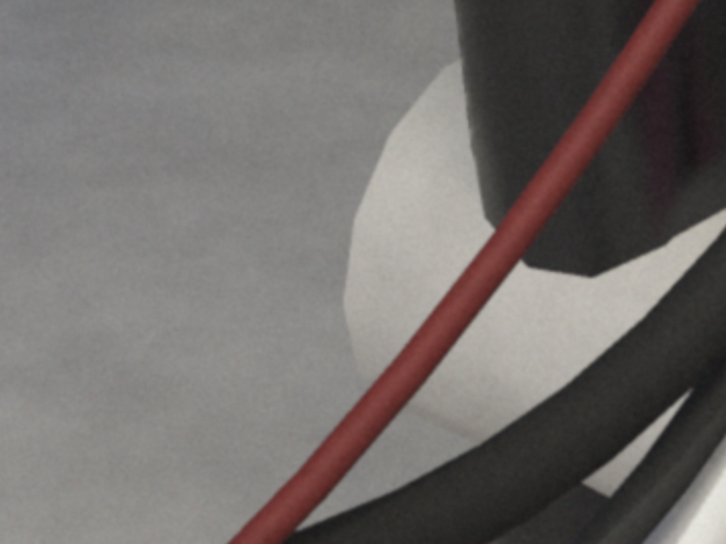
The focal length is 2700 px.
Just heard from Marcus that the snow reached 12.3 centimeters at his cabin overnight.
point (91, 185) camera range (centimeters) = 95.7
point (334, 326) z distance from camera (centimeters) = 87
